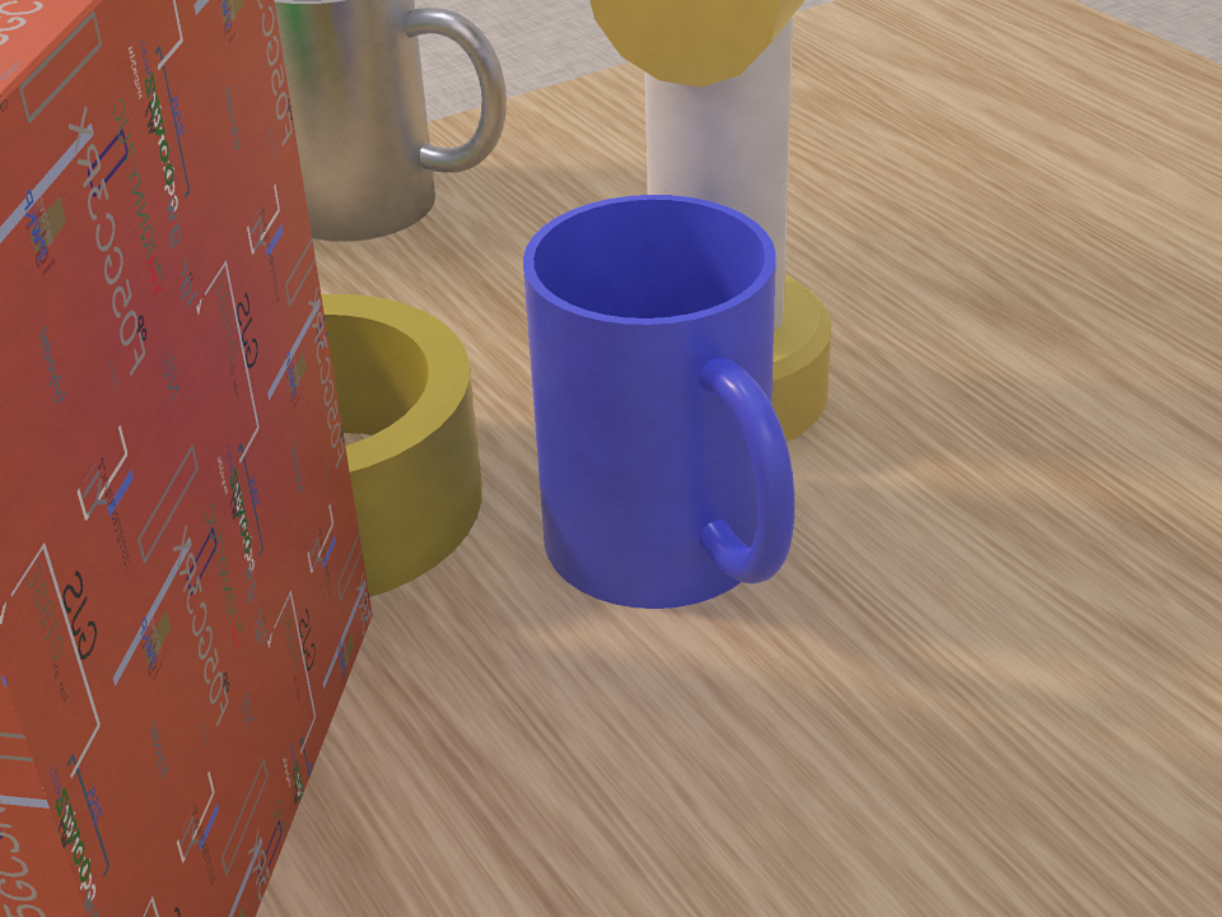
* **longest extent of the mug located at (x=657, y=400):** 12.2 cm
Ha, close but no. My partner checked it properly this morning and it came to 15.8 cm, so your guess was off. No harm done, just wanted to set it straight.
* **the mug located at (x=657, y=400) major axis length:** 15.8 cm
